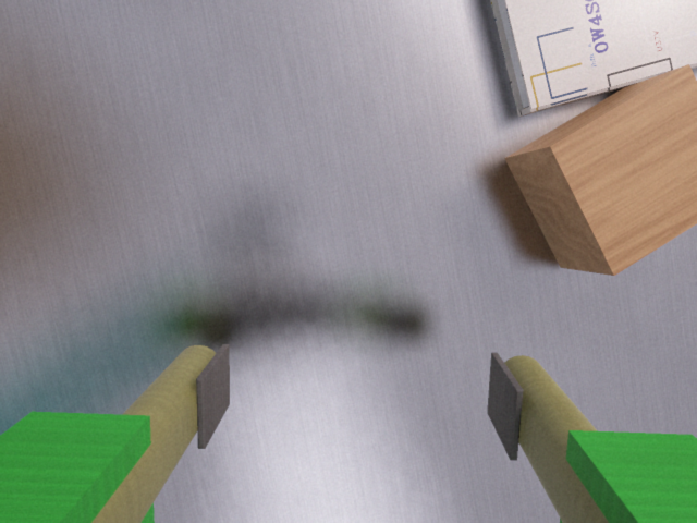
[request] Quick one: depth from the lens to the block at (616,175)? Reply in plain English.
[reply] Approximately 174 mm.
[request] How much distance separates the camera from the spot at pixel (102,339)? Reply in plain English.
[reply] Roughly 183 mm.
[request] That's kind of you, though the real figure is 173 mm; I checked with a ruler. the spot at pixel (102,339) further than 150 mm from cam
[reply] yes
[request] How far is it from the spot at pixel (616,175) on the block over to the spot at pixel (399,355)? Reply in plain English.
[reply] It comes to 86 mm.
